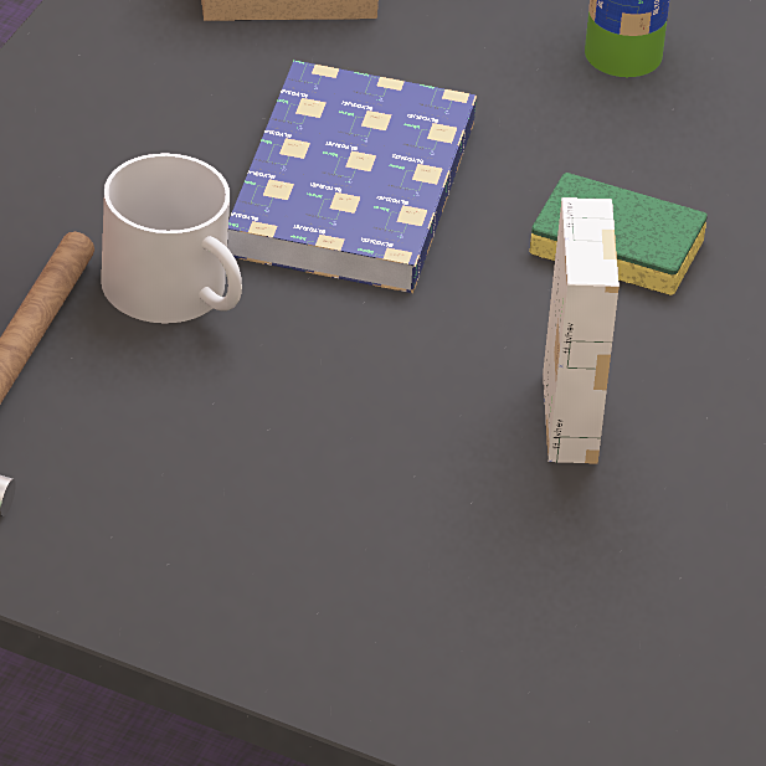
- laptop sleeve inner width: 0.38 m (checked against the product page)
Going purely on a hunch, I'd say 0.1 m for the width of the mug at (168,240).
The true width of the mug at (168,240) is 0.09 m.
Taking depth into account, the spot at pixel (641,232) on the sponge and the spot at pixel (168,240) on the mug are 0.36 m apart.
